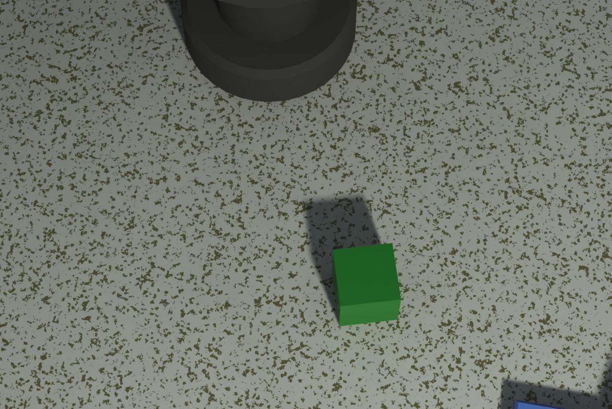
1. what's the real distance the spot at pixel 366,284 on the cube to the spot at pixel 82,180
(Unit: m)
Approximately 0.179m
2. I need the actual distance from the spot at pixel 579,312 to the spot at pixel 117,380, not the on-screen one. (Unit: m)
Approximately 0.254m
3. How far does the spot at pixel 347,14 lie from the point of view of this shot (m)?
Approximately 0.83m
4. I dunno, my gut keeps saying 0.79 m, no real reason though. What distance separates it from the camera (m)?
Approximately 0.83m
